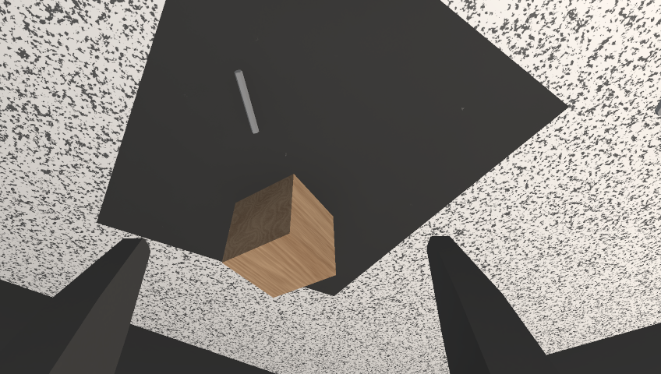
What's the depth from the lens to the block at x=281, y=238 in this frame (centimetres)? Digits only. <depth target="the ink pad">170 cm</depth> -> 20.7
